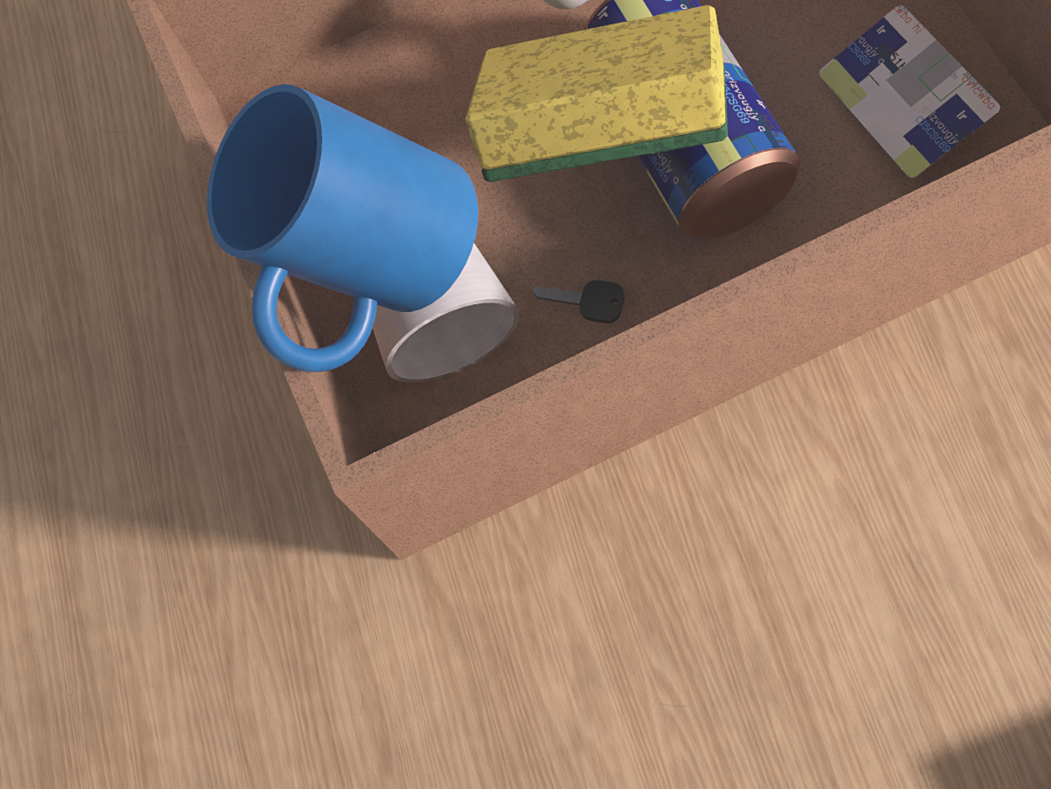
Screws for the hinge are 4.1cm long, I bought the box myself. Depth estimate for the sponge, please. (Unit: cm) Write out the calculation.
Physical span ≈ 11.5 cm
Edge pixels: (466, 117), (724, 71)
Span in pixels = √((724 - 466)² + (117 - 71)²) = 262 px
Focal length ≈ 1280 px
Distance = focal length × physical span / span in pixels = 1280 × 11.5 / 262 = 56.2 cm
